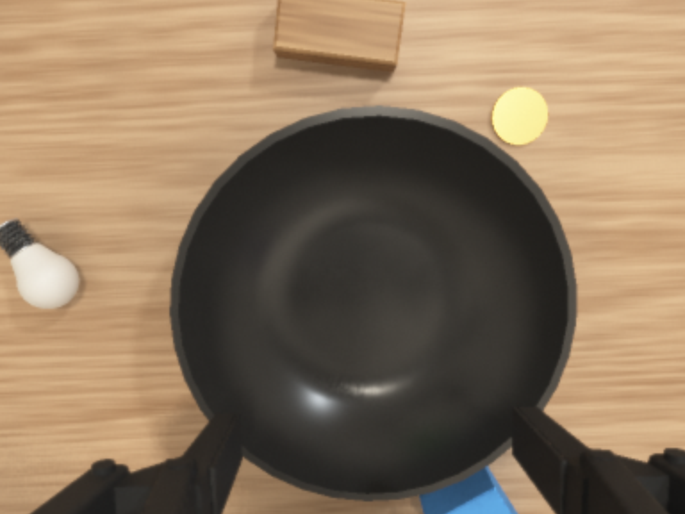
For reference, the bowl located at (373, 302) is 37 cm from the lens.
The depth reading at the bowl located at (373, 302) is 37 cm.
